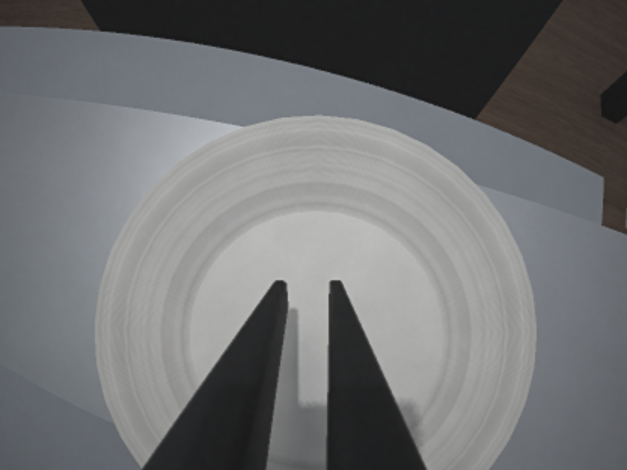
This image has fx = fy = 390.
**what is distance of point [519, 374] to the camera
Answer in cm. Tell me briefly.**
It's 19.7 cm away.

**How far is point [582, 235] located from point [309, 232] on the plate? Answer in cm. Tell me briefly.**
About 20.1 cm, straight-line.

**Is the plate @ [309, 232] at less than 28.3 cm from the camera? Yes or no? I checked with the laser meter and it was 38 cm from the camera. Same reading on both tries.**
No

